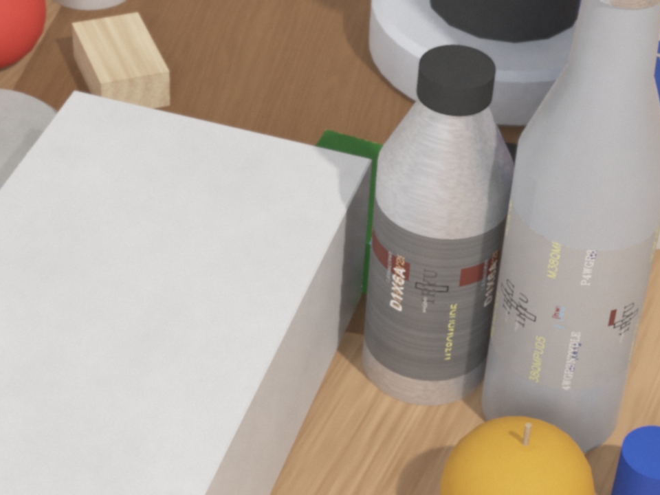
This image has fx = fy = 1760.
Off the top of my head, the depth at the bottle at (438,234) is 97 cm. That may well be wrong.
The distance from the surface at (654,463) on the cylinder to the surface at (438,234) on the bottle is 12.6 cm.
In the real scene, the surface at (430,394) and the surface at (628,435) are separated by 9.1 cm, point to point.
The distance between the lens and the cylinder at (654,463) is 70.2 cm.
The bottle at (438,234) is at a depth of 70 cm.
